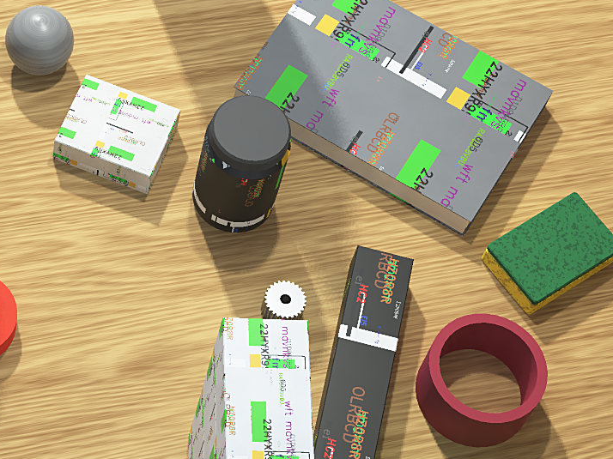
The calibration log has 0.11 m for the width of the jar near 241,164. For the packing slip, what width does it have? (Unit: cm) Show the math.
Physical span ~ 11.0 cm (as stated)
Answer: 11.0 cm
